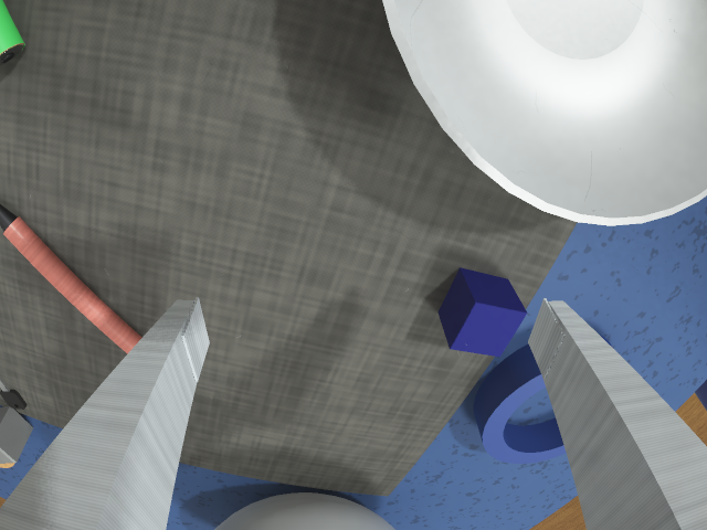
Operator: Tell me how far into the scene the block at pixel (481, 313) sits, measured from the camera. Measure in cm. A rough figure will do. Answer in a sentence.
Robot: The depth is 18 centimeters.
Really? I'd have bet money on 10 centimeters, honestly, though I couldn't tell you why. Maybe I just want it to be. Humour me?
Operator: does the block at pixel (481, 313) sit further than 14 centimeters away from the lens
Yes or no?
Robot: yes
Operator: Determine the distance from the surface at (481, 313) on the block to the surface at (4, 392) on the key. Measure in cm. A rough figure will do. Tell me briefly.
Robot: Looks like 32 centimeters.
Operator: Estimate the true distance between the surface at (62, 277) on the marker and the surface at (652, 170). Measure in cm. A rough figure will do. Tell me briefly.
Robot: Close to 27 centimeters.
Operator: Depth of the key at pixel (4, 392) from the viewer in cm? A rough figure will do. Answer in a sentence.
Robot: I'd estimate 24 centimeters.
